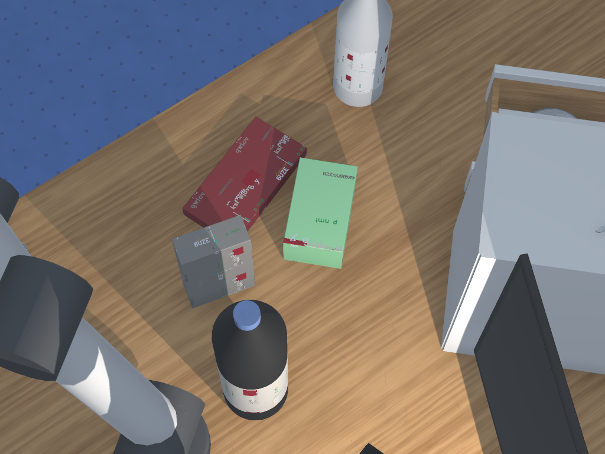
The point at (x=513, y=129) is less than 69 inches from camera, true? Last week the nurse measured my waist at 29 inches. Yes.
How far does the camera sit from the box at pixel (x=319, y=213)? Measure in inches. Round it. Depth: 62 inches.
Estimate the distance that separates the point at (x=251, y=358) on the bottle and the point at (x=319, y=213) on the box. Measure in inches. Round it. Roughly 13 inches.
